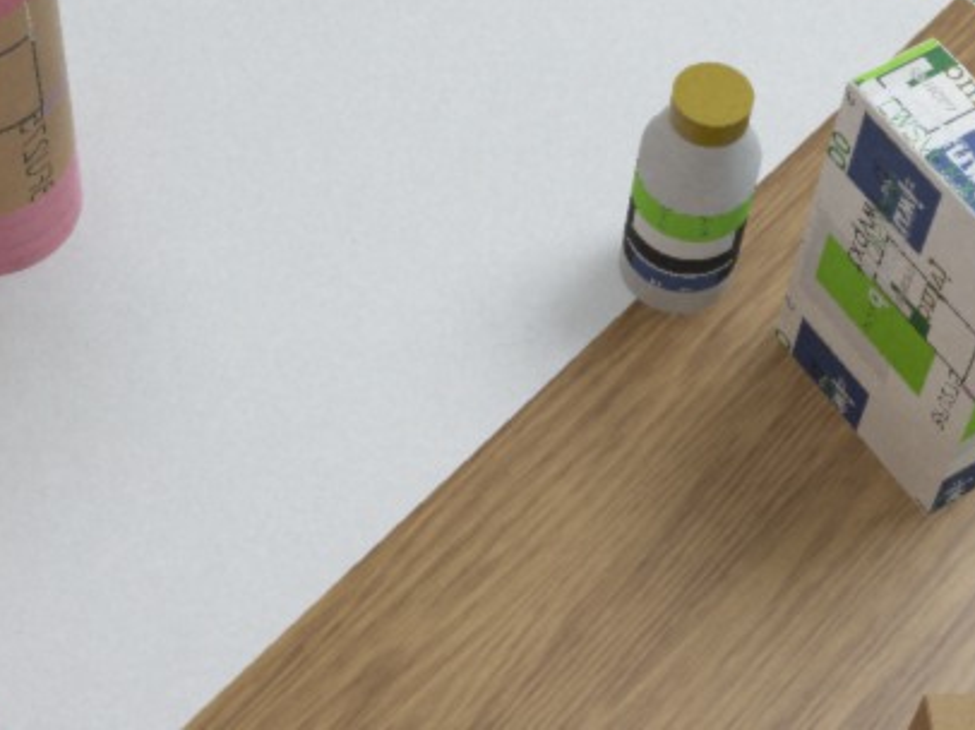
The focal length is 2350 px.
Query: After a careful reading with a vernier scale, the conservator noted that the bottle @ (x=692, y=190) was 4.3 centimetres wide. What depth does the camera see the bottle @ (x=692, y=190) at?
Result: 85.7 centimetres.
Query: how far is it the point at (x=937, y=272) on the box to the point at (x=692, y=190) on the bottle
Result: 10.3 centimetres.
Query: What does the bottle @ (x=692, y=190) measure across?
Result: 4.3 centimetres.
